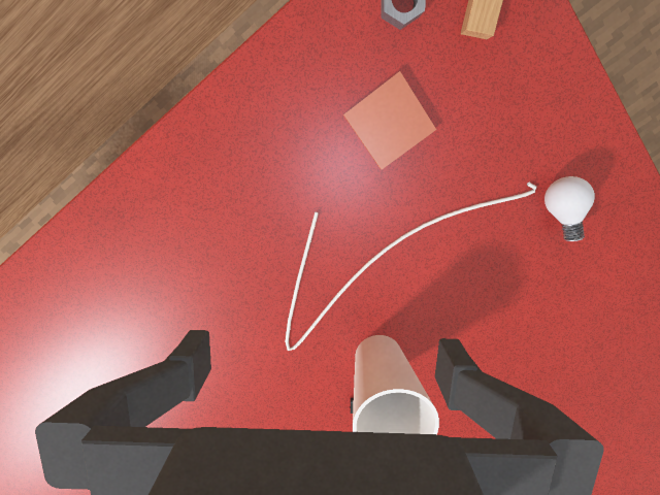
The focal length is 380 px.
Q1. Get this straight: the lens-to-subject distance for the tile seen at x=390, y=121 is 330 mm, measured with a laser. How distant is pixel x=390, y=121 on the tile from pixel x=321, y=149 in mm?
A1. Approx. 65 mm

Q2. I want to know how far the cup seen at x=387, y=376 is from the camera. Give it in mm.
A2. Approx. 316 mm

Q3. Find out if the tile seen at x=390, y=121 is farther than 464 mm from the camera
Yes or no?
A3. No

